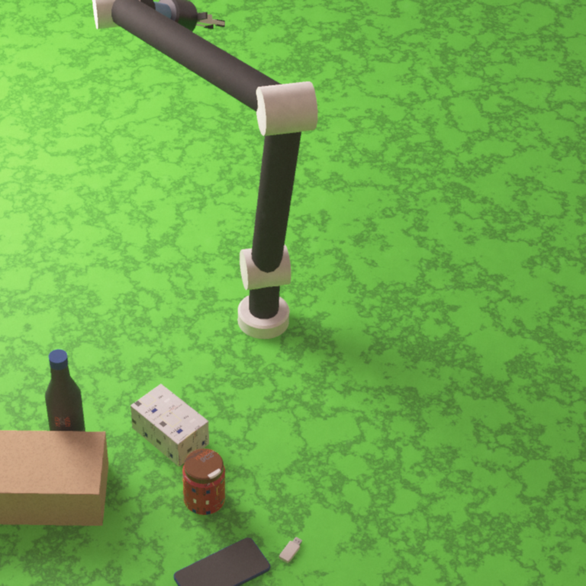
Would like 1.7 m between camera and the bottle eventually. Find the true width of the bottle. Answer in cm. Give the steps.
Depth: about 203.3 cm
Edges: (45, 393), (79, 388)
Span in the image = sqrt((79 - 45)^2 + (393 - 388)^2) = 34 px
Focal length: about 1250 px
Actual span = depth * span in the image / focal length = 203.3 * 34 / 1250 = 5.5 cm
